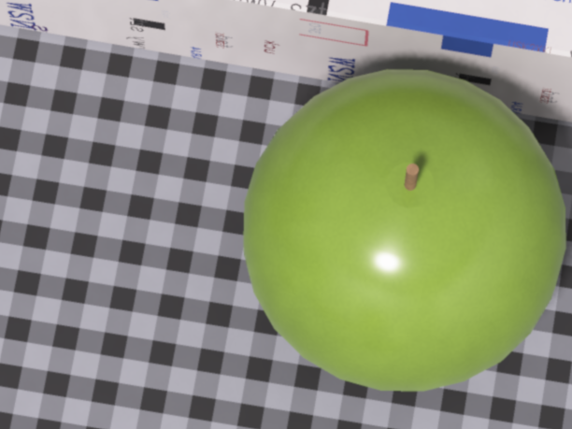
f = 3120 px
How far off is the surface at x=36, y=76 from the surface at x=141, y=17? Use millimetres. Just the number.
34
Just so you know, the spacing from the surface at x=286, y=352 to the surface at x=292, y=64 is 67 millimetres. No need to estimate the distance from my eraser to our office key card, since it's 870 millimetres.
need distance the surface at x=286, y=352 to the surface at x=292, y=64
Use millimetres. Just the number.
67
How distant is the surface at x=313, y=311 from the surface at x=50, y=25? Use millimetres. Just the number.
110
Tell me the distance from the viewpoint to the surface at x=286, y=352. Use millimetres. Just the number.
705
